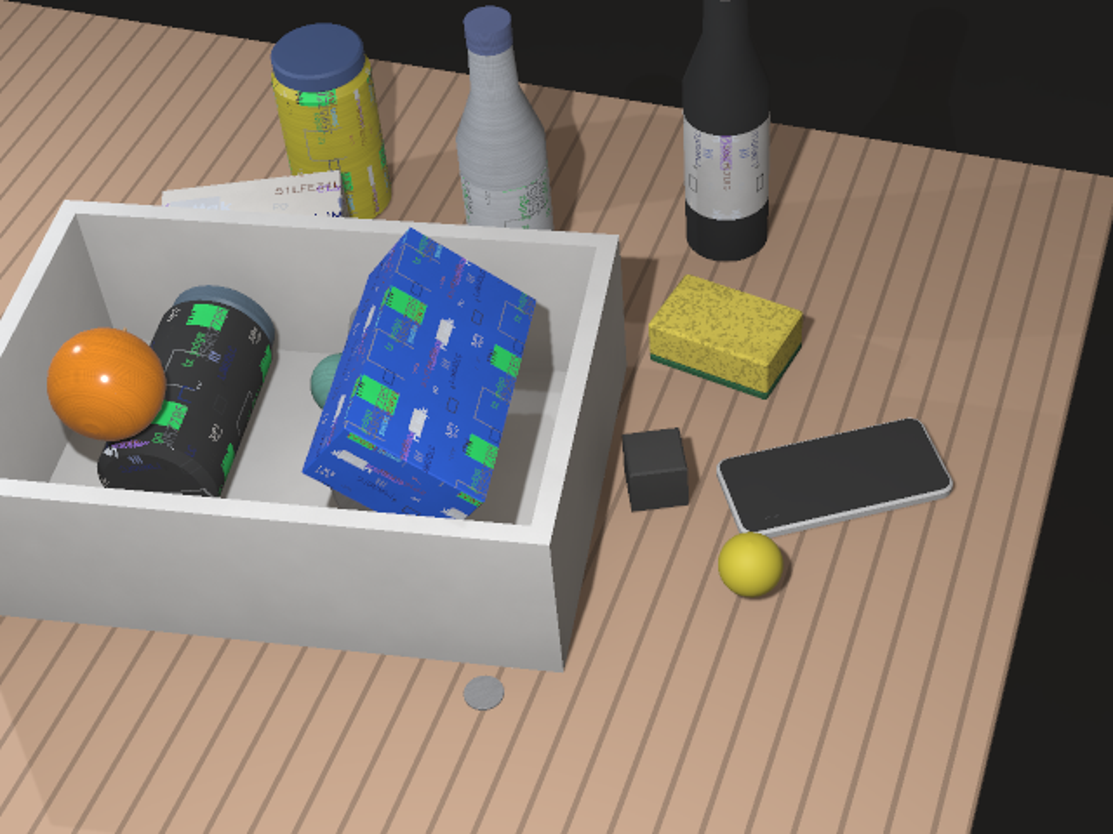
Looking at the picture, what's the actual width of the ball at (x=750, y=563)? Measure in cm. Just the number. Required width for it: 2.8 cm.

3.8

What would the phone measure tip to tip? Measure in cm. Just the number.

14.1

